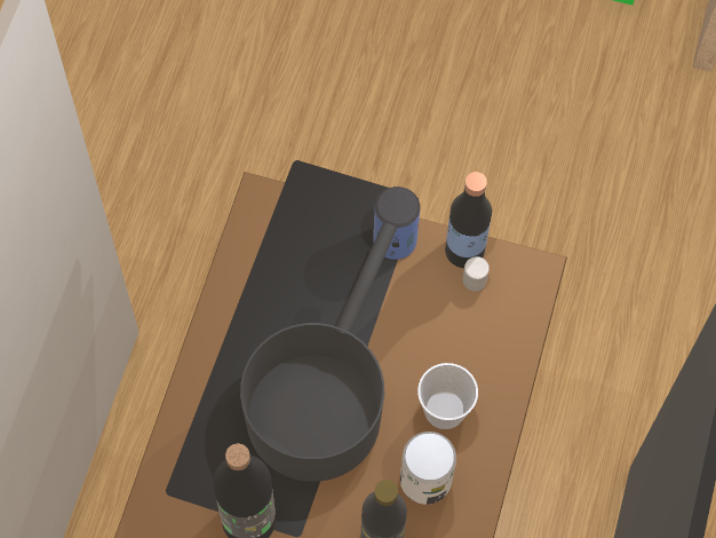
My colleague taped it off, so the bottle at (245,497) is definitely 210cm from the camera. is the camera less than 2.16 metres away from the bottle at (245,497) Yes
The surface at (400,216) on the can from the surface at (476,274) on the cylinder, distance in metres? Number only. 0.14
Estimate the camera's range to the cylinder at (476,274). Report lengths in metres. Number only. 2.39
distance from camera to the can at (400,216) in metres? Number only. 2.35
